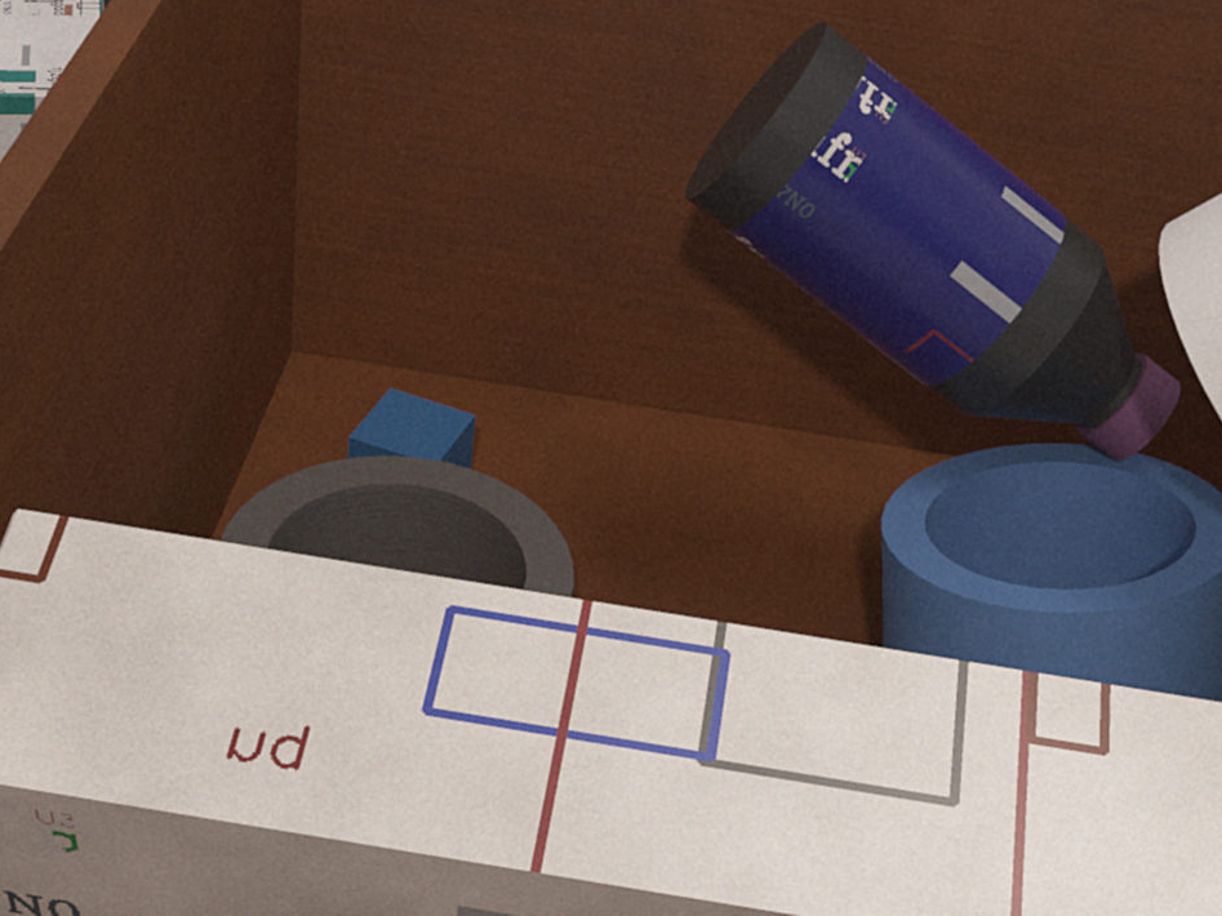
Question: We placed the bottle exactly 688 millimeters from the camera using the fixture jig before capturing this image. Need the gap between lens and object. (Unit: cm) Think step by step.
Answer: Depth = 68.8 cm (your figure)
No estimate is needed, so the answer is 68.8 cm.
